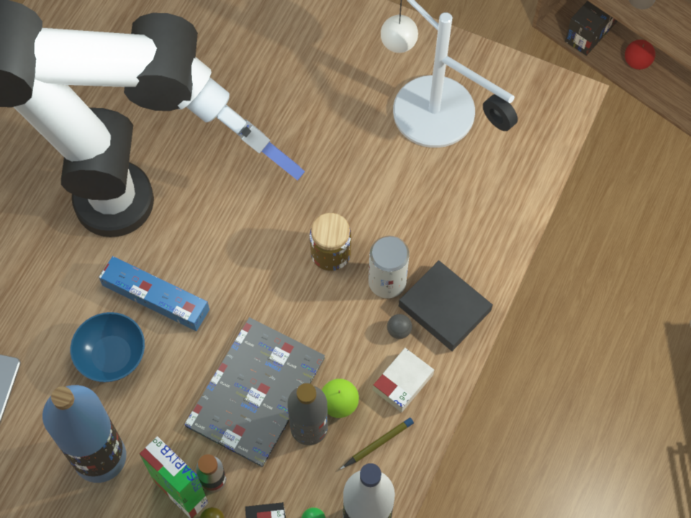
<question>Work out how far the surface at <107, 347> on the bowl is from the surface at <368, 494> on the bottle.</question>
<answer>1.9 ft.</answer>
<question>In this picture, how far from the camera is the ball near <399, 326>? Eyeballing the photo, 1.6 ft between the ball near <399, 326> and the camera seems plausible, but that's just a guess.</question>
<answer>7 ft.</answer>
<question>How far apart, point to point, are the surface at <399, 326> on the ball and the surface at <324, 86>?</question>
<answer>1.7 ft.</answer>
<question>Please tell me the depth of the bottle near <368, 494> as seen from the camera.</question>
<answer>5.9 ft.</answer>
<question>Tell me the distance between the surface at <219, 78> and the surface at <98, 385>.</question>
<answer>2.1 ft.</answer>
